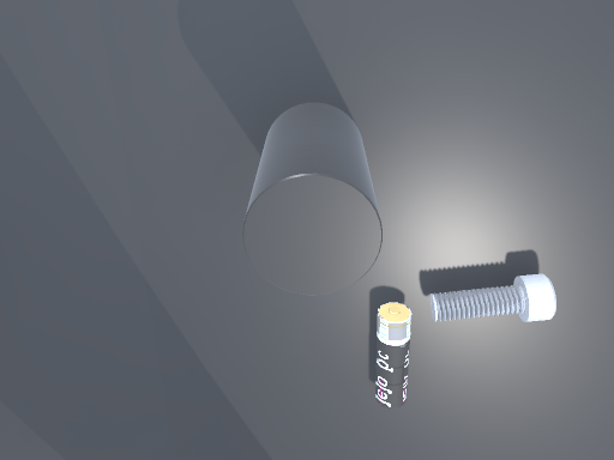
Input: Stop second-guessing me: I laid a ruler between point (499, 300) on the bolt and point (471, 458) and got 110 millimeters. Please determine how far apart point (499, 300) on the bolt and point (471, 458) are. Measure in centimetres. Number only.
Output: 11
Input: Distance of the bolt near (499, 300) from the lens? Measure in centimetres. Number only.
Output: 19.9
